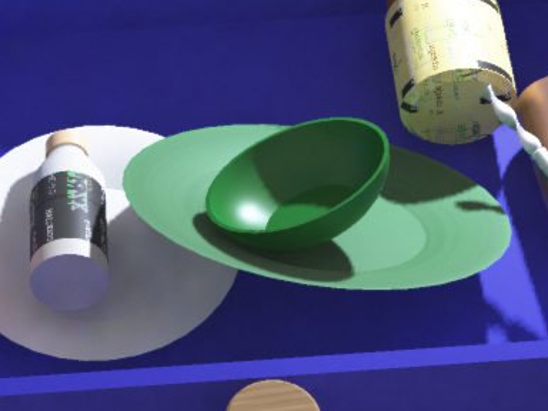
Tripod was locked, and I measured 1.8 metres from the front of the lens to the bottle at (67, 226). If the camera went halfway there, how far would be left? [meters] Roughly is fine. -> 0.9
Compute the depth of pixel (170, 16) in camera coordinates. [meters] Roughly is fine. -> 2
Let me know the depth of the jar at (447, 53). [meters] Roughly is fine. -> 1.9
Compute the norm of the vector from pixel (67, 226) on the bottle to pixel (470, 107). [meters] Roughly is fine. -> 0.3
